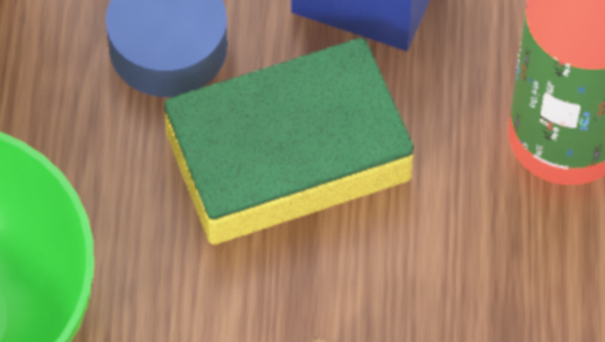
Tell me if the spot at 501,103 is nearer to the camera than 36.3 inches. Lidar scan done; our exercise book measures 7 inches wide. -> no
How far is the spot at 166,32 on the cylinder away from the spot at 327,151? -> 3.8 inches
